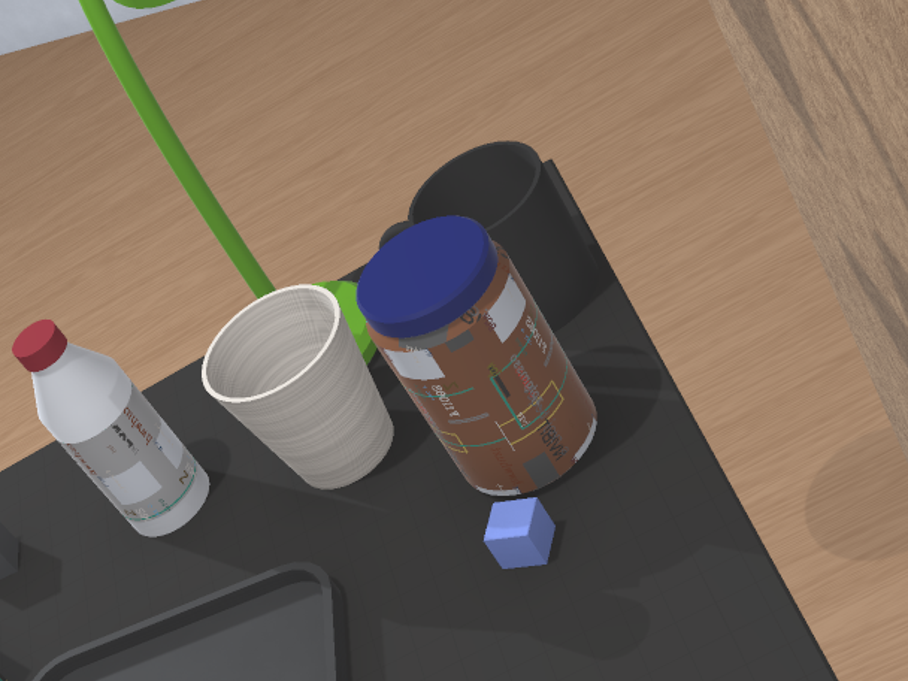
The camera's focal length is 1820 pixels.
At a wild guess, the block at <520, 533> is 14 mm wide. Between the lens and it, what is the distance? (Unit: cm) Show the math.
True size ≈ 3.8 cm
Edges: (484, 537), (553, 529)
Size in pixels = sqrt((553 - 484)^2 + (537 - 529)^2) = 69 px
Depth = focal length * true size / size in pixels = 1820 * 3.8 / 69 = 100.2 cm
